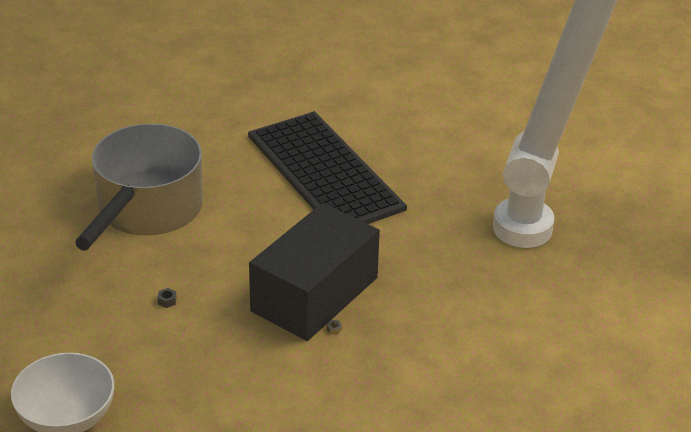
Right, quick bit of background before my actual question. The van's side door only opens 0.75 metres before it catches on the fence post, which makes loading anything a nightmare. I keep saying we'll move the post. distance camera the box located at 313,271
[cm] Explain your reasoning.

Physical size ≈ 14.0 cm
Endpoints: (282, 234), (346, 305)
Apparent size = sqrt((346 - 282)^2 + (305 - 234)^2) = 96 px
Focal length ≈ 1400 px
Distance = focal length * physical size / apparent size = 1400 * 14.0 / 96 = 204.2 cm
